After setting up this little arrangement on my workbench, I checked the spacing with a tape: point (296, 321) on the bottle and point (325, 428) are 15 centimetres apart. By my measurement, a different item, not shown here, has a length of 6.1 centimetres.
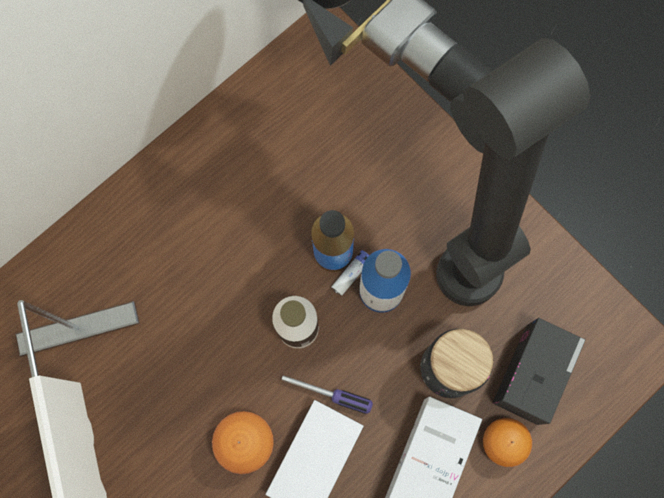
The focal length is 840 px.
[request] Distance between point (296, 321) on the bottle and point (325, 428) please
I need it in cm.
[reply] 15
